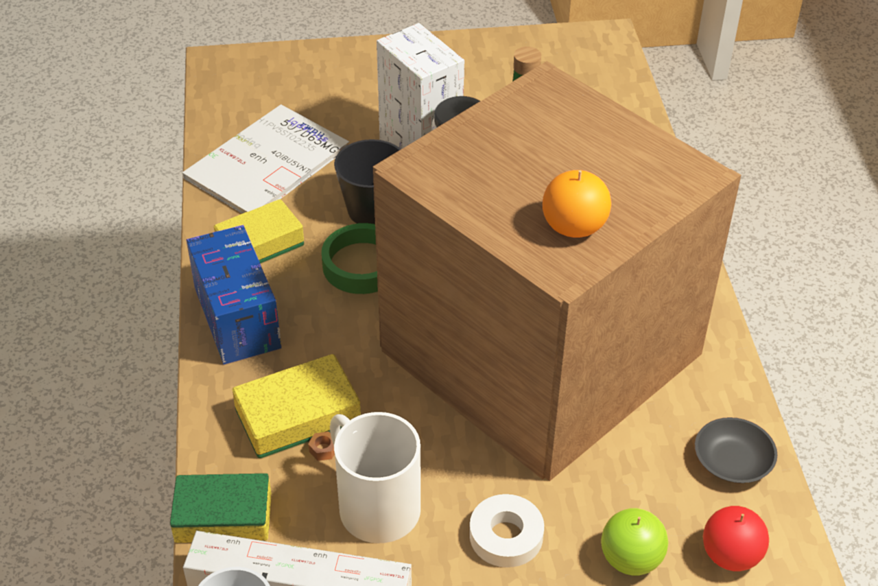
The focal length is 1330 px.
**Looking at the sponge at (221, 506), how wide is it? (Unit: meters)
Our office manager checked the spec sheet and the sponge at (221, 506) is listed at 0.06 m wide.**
0.06

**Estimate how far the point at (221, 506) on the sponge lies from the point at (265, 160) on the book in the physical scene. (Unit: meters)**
0.53

